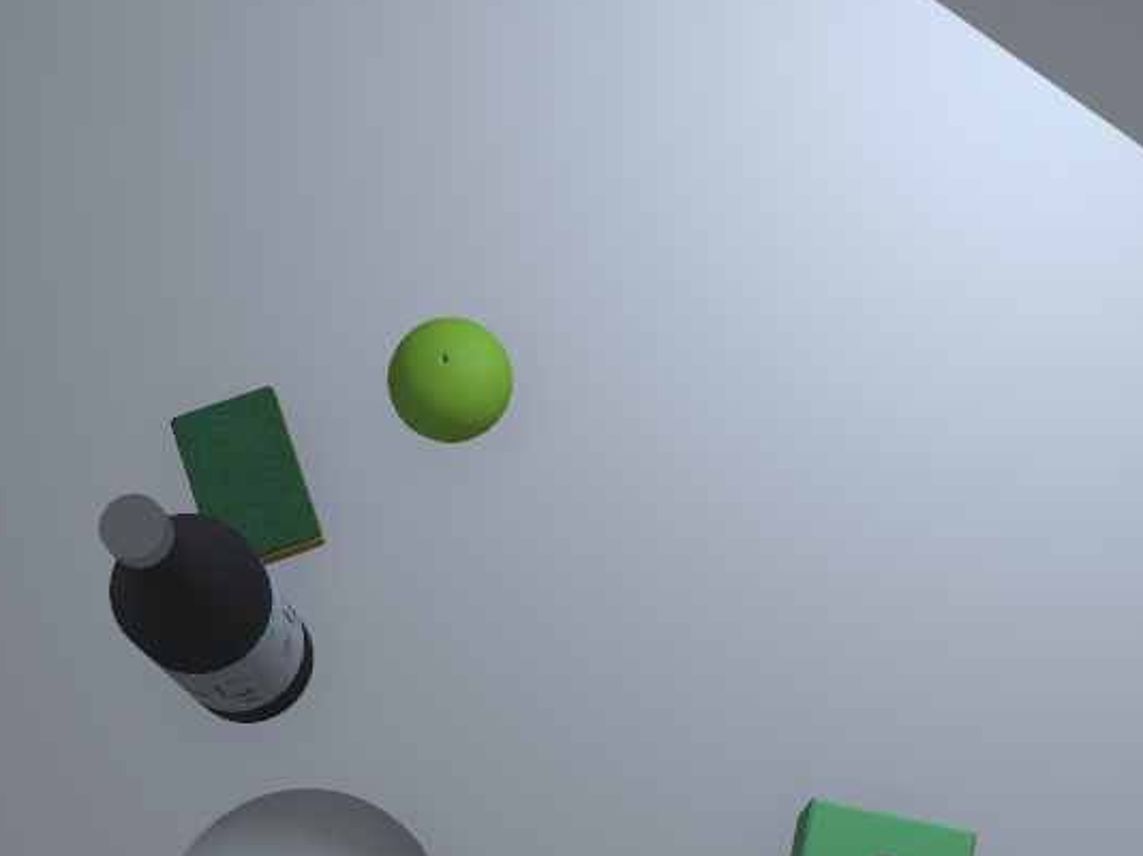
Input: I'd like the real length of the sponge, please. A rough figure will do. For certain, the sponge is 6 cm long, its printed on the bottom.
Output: 6 cm.
